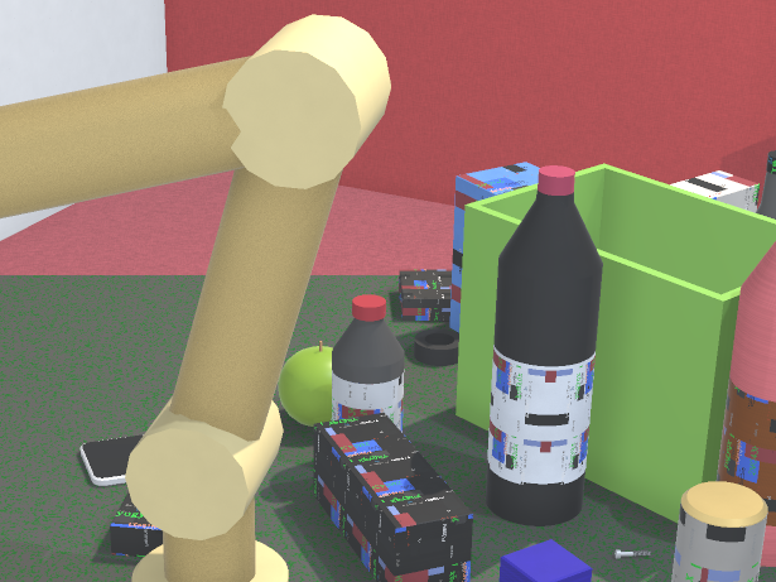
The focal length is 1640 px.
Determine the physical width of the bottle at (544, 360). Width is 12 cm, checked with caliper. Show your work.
Real span: about 12.0 cm (given)
No estimate is needed, so the answer is 12.0 cm.
